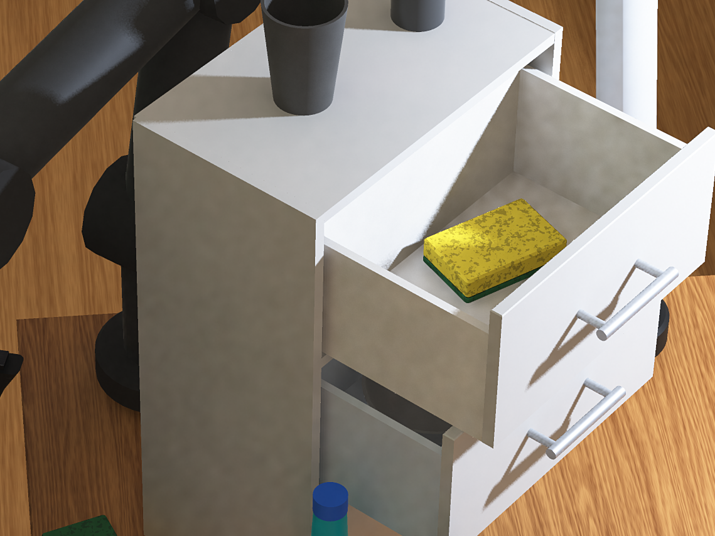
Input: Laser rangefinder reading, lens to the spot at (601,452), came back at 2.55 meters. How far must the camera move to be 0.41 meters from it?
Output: 2.14 meters
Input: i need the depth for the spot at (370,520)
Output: 2.38 meters
